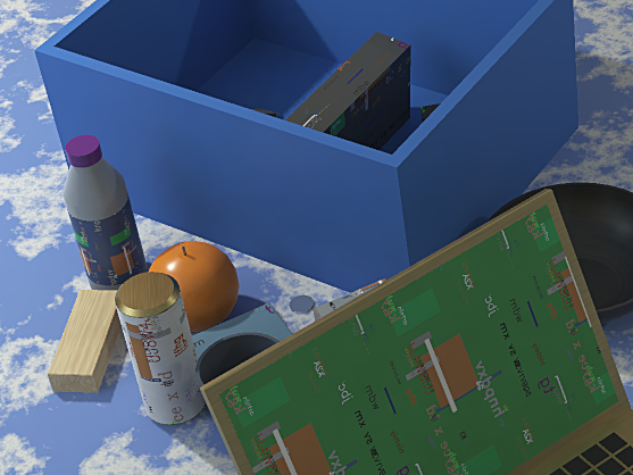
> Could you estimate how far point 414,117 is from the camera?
Point 414,117 is at a depth of 1.78 meters.
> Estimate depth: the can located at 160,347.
The camera depth at the can located at 160,347 is 1.44 meters.
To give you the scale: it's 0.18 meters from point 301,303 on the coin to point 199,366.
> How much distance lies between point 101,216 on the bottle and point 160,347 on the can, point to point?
The Euclidean distance from point 101,216 on the bottle to point 160,347 on the can measures 0.17 meters.
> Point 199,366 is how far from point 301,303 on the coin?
The vector from point 301,303 on the coin to point 199,366 has a length of 0.18 meters.
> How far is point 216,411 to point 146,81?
Measured in 3D, the distance from point 216,411 to point 146,81 is 0.39 meters.
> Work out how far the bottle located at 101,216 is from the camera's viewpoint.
The range from the camera to the bottle located at 101,216 is 1.46 meters.
